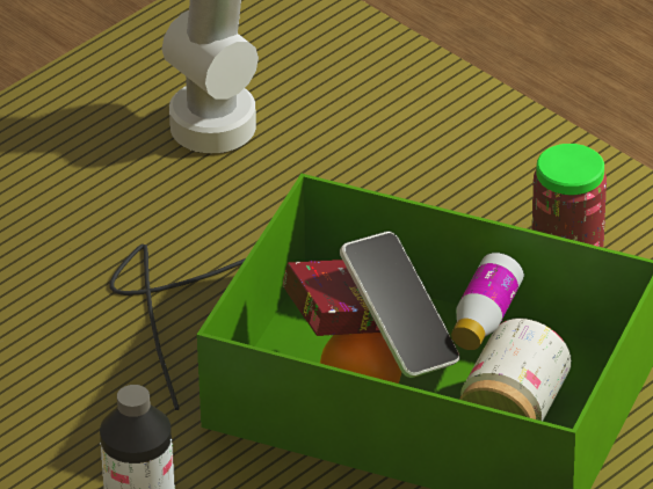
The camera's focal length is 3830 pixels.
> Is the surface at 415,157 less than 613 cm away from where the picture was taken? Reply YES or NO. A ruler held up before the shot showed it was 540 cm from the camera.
YES
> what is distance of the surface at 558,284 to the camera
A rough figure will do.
506 cm
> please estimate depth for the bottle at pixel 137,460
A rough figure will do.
476 cm
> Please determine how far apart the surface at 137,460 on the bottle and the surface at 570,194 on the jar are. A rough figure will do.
75 cm
